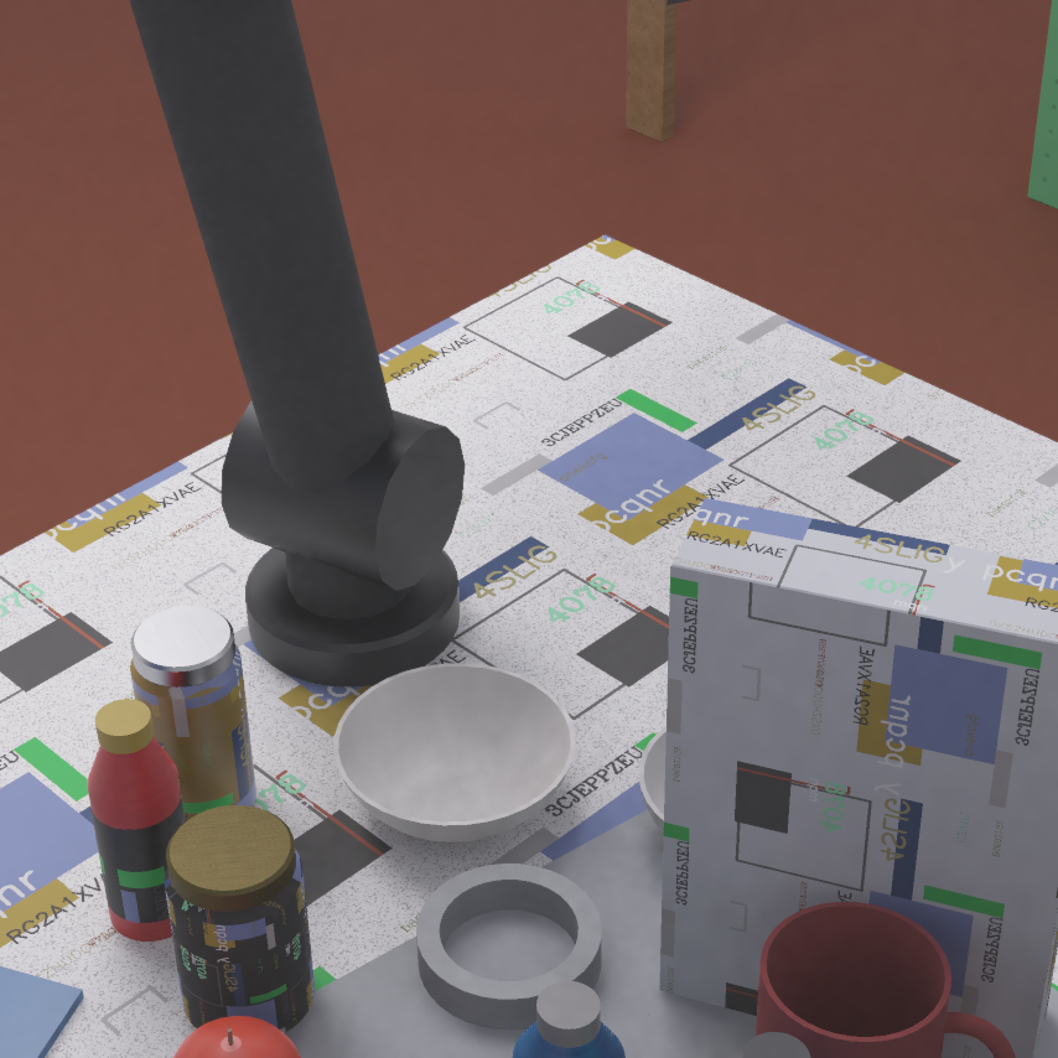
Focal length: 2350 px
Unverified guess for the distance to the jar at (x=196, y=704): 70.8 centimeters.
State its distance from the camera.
132.5 centimeters

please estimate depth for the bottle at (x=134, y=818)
126.7 centimeters

